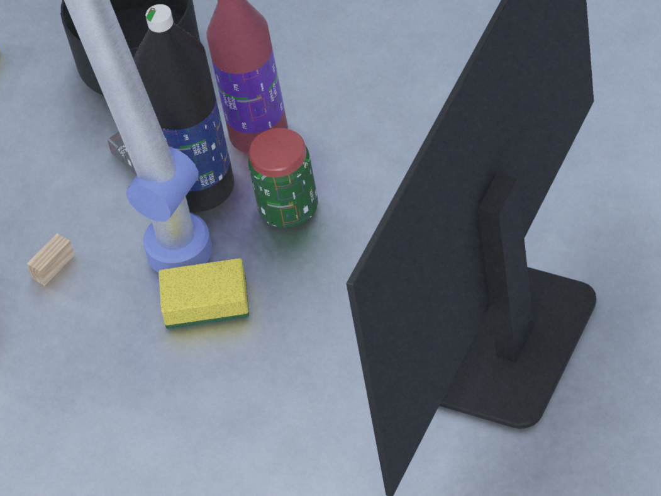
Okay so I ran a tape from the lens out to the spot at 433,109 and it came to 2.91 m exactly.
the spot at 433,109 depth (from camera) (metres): 2.91
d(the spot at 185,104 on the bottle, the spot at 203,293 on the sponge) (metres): 0.18
